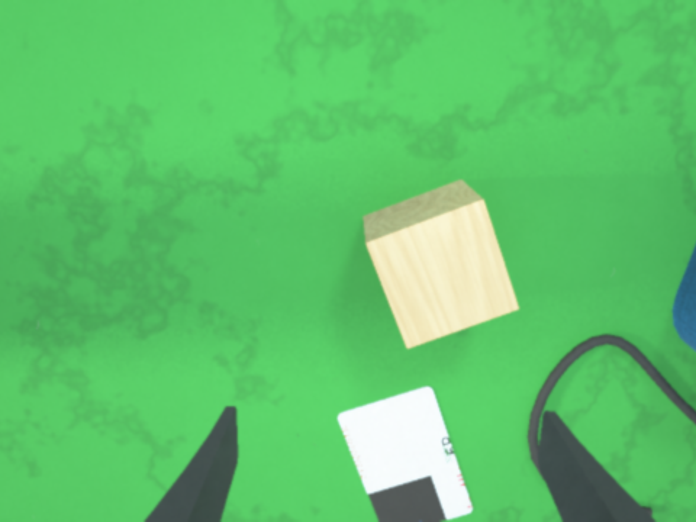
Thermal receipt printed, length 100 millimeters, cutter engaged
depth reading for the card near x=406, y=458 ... 344 millimeters.
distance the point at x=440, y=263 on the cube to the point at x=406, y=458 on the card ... 140 millimeters.
